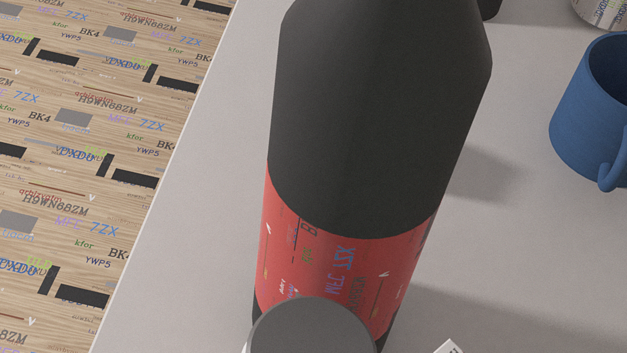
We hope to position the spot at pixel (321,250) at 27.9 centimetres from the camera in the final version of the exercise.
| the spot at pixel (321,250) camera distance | 36.4 centimetres |
